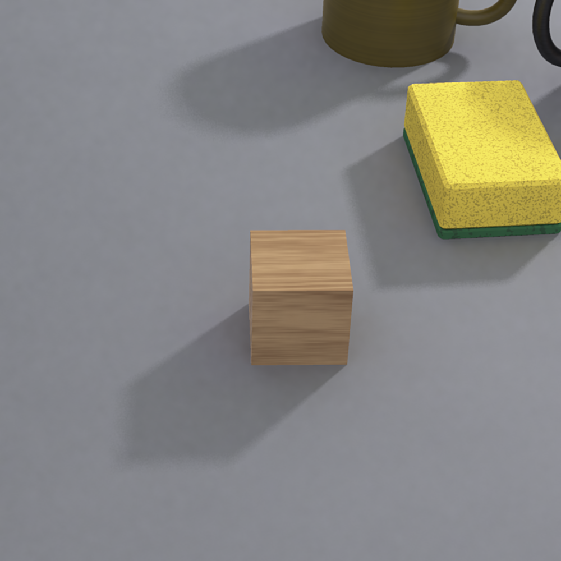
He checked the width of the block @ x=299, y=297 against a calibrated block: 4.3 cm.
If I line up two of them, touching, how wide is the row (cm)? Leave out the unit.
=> 8.6
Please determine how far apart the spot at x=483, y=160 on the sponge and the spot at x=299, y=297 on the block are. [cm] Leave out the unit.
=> 14.6
